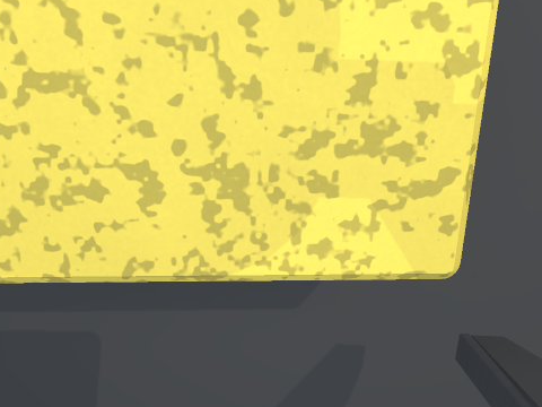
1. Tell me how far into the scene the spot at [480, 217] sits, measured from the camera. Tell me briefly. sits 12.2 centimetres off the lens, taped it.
Seen from the camera, the spot at [480, 217] lies at a depth of 12.2 centimetres.
